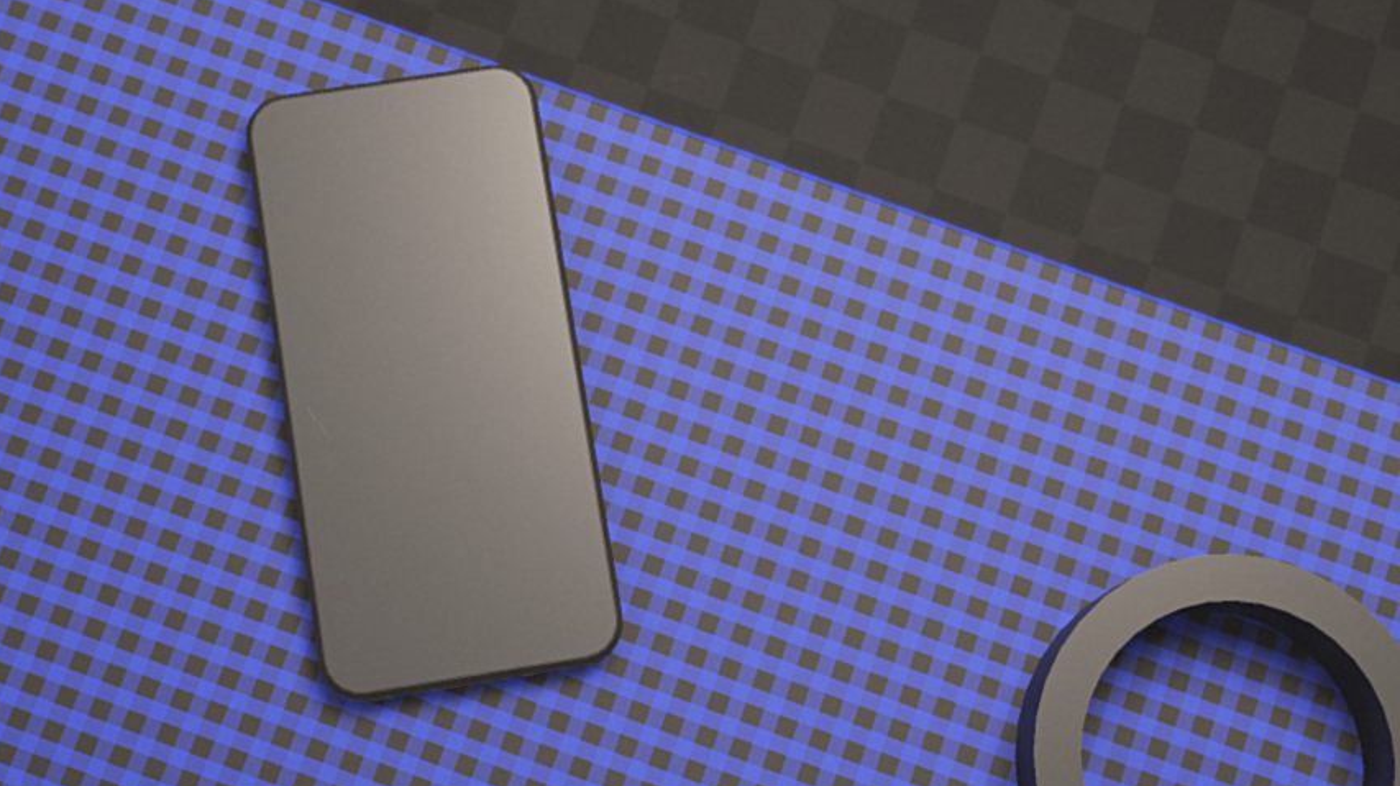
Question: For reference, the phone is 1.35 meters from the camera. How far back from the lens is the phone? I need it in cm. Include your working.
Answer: Depth ≈ 135.0 cm (your figure)
Answer: 135.0 cm
